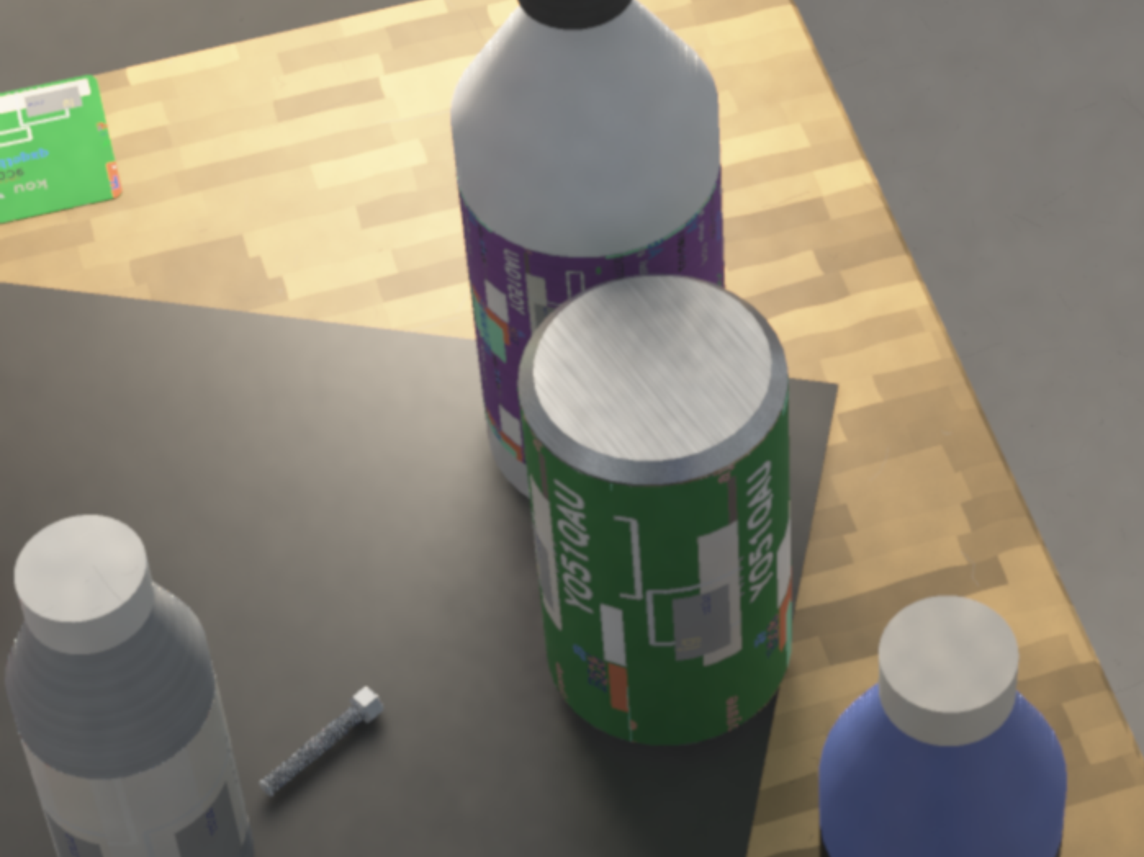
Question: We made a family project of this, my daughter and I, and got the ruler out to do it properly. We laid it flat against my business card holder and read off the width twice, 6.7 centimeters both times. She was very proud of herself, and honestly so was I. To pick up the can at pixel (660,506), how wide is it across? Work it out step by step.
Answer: Depth ~ 84.6 cm
Edge pixels: (533, 513), (790, 508)
Apparent size = sqrt((790 - 533)**2 + (513 - 508)**2) = 257 px
Focal length ~ 3400 px
Physical size = depth * apparent size / focal length = 84.6 * 257 / 3400 = 6.4 cm
